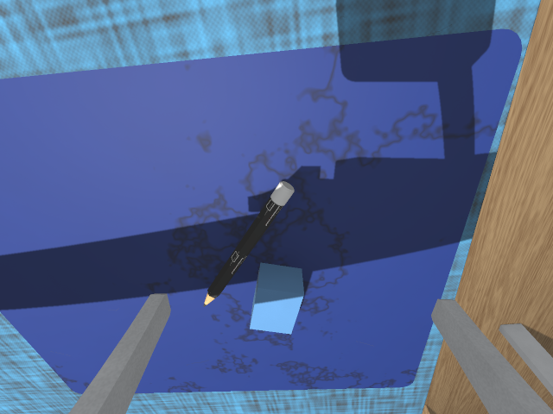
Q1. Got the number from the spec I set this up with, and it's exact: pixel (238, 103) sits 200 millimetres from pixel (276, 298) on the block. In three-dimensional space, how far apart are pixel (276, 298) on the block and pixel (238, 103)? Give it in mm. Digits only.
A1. 200

